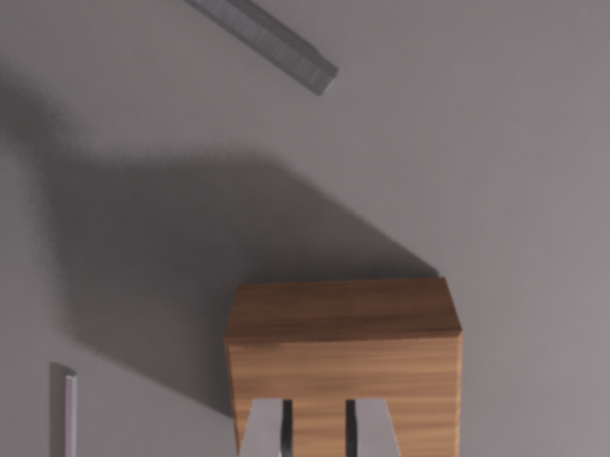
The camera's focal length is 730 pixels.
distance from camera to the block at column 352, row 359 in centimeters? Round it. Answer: 17 centimeters.
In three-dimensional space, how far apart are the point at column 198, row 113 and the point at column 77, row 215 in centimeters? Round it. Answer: 4 centimeters.
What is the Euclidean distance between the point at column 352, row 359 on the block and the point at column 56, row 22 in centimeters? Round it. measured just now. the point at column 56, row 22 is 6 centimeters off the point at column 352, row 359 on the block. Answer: 6 centimeters.
